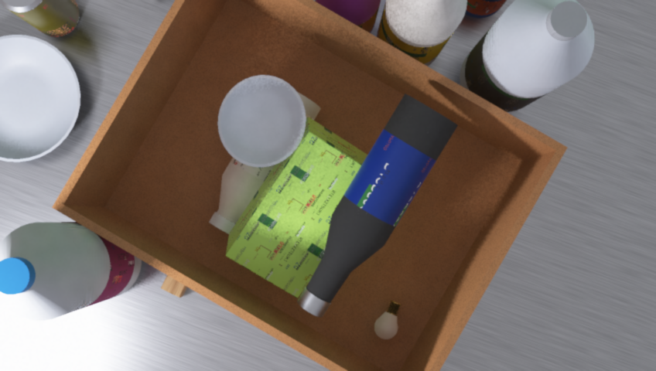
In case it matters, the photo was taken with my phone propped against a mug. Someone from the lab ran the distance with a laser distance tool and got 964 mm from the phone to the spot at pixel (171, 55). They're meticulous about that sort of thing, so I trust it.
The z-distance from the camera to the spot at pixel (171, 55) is 964 mm.
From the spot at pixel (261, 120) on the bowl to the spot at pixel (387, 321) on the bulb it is 266 mm.
